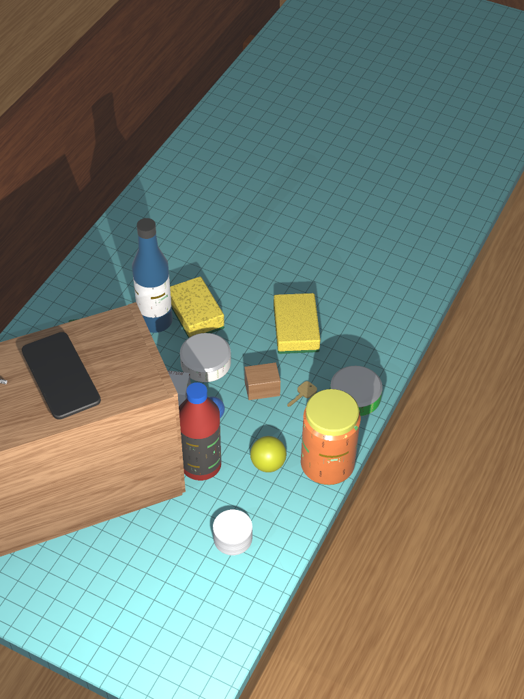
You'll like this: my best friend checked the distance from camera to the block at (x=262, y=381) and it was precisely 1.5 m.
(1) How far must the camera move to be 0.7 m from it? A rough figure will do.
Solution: 0.8 m.
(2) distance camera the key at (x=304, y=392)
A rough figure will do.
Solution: 1.5 m.
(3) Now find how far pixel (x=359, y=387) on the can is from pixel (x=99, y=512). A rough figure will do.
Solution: 0.4 m.
